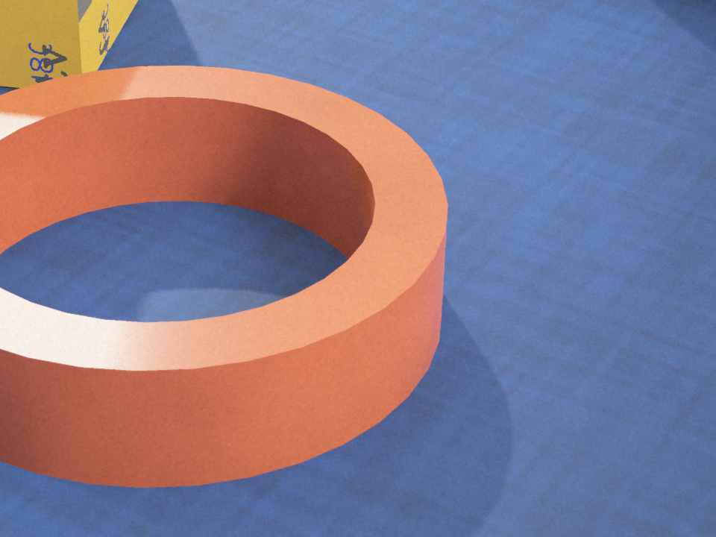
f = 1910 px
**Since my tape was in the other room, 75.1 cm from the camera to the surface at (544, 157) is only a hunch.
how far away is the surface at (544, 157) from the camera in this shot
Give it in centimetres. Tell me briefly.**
The z-distance from the camera to the surface at (544, 157) is 40.5 cm.

